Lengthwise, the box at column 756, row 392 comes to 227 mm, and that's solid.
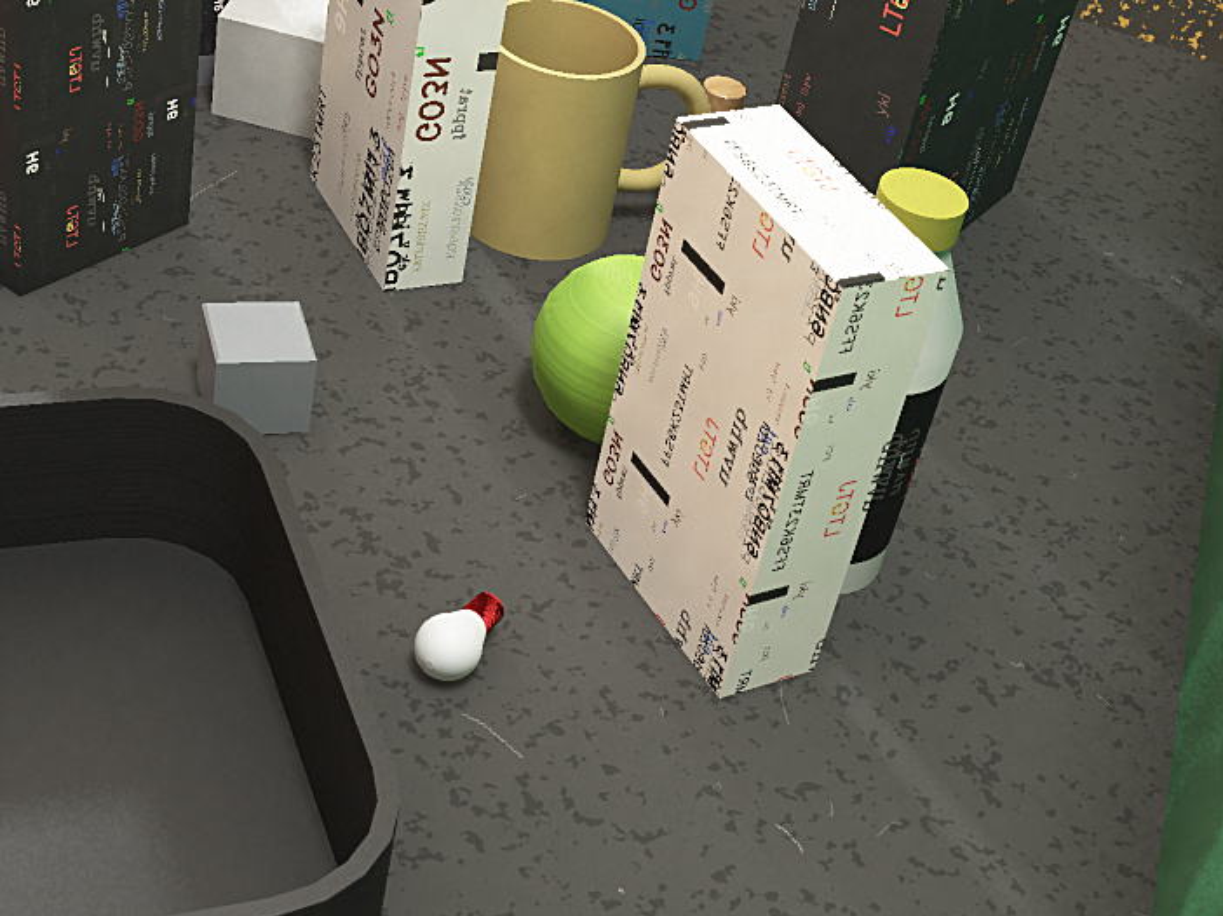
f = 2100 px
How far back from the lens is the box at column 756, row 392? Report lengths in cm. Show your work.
True span ≈ 22.7 cm (from the question)
Edge pixels: (702, 677), (822, 149)
Apparent span = √((822 − 702)² + (677 − 149)²) = 541 px
Distance from the camera = focal length × true span / apparent span = 2100 × 22.7 / 541 = 88.1 cm
